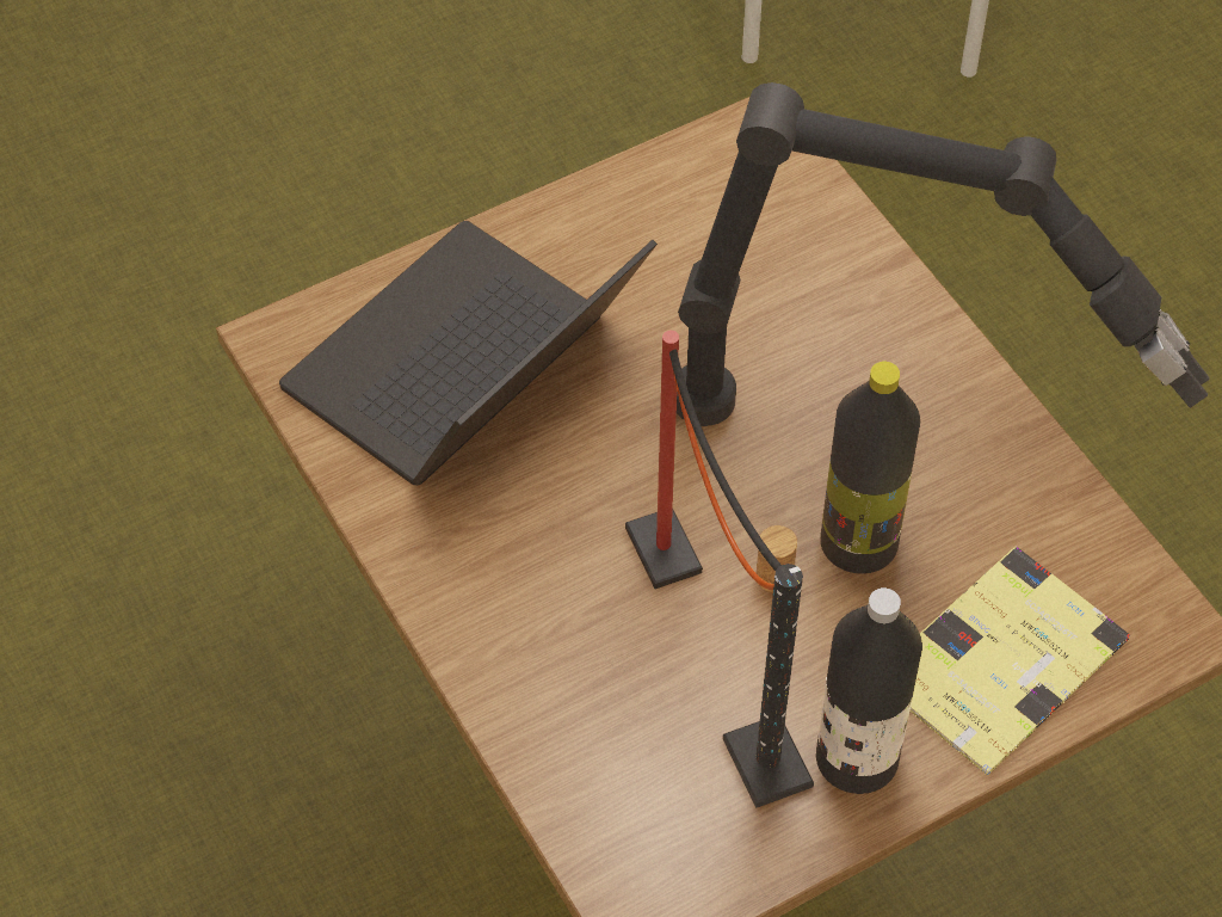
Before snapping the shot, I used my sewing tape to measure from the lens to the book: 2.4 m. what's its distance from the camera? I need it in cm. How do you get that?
Depth ≈ 240.0 cm (as stated)
There's nothing to calculate: the depth is 240.0 cm.
